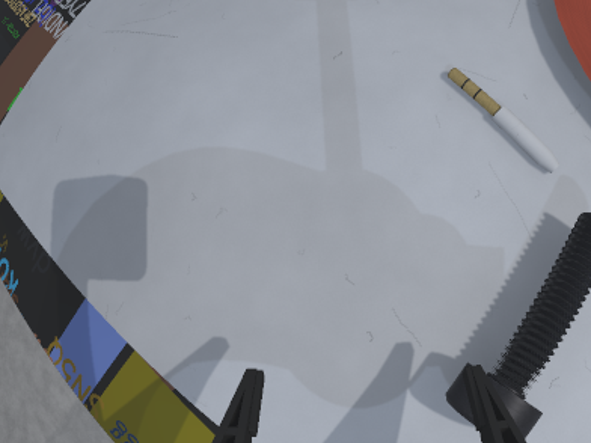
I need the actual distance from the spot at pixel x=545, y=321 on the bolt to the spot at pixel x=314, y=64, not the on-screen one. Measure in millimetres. Roughly 159 millimeters.
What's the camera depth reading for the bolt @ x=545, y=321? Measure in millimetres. I'd say 126 millimeters.
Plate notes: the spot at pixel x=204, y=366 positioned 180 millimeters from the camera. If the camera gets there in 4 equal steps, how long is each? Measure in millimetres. Going by the figure you gave, it's 45 millimeters.
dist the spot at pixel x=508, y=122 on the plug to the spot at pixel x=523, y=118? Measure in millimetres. It comes to 17 millimeters.
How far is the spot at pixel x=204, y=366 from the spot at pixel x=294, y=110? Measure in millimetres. 132 millimeters
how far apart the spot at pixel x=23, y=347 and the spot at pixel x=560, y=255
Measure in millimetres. 1703 millimeters
